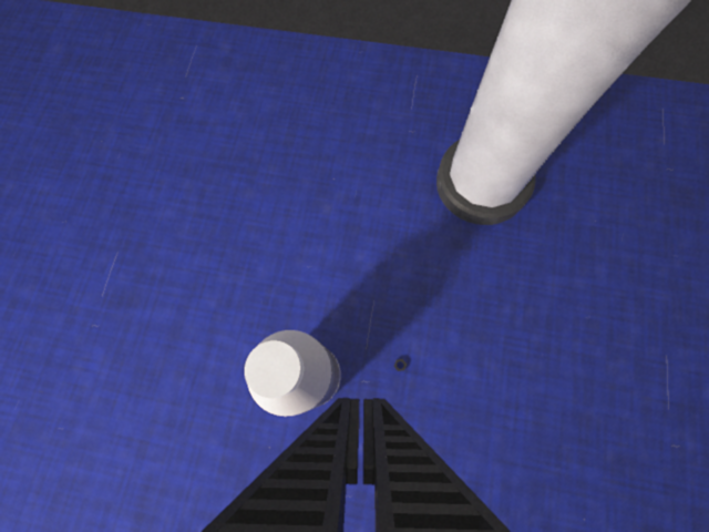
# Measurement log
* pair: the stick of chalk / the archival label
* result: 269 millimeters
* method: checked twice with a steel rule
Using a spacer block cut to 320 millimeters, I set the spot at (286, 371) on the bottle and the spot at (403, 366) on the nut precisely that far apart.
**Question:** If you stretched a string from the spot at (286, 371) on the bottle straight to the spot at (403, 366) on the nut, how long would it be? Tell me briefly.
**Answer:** Based on your figure, 320 millimeters.

